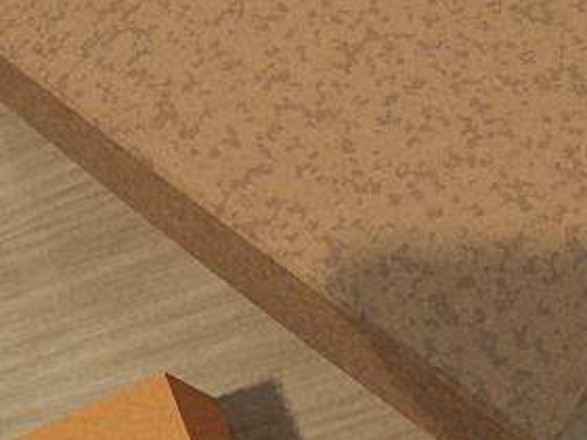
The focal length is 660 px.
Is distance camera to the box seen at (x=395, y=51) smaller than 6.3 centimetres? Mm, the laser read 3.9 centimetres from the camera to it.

Yes.

